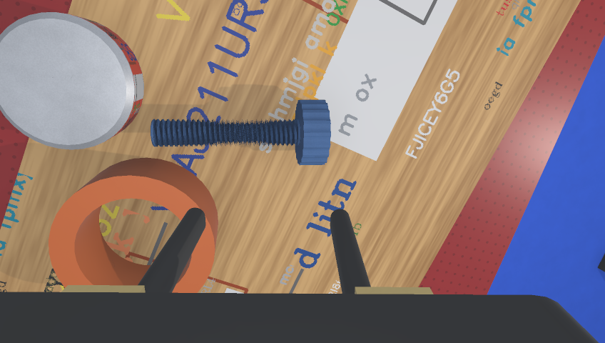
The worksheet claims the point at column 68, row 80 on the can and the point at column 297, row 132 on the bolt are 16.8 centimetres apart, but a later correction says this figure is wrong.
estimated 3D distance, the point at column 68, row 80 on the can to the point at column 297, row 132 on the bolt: 15 centimetres
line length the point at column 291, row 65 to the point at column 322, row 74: 2.5 centimetres
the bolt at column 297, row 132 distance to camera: 27.8 centimetres
